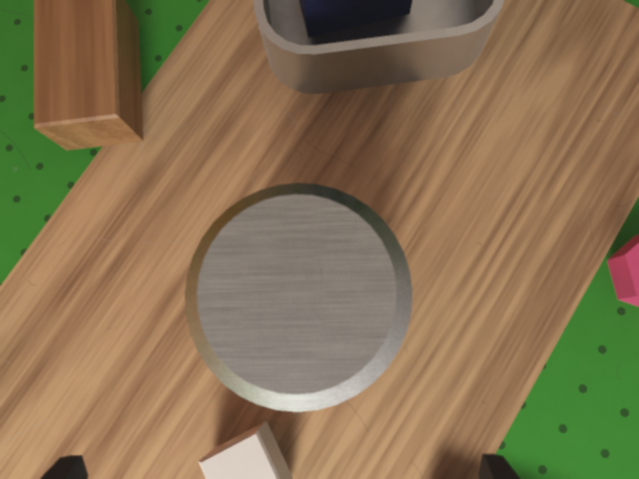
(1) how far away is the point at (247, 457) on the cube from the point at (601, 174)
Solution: Roughly 20.9 centimetres
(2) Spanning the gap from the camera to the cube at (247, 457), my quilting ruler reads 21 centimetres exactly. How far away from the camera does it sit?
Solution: 21 centimetres
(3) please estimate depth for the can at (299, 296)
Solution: Roughly 11.6 centimetres
